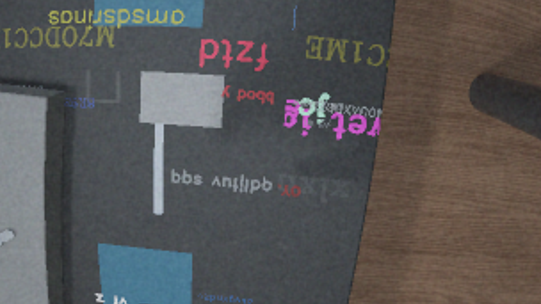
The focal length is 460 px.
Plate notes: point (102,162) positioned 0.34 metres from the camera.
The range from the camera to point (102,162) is 0.34 metres.
